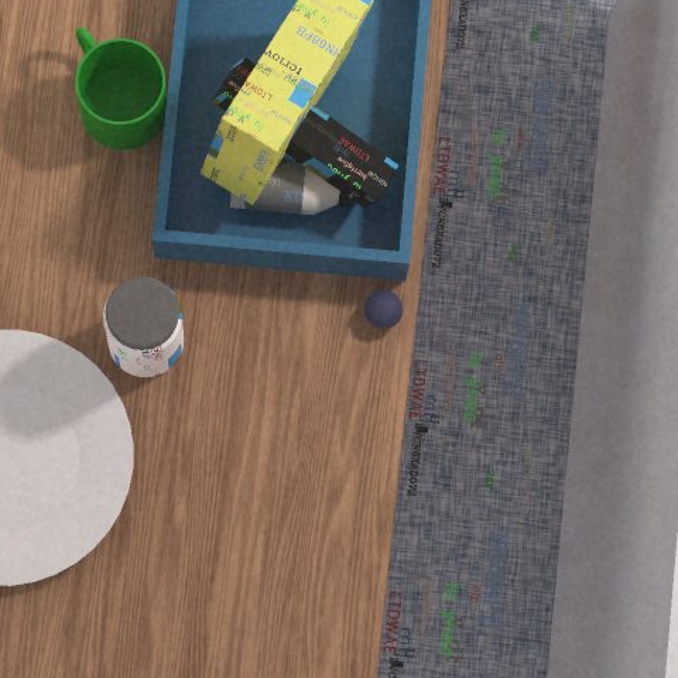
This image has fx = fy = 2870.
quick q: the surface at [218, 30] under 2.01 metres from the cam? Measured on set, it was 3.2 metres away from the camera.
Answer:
no
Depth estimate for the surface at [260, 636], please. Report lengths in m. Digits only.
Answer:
3.06
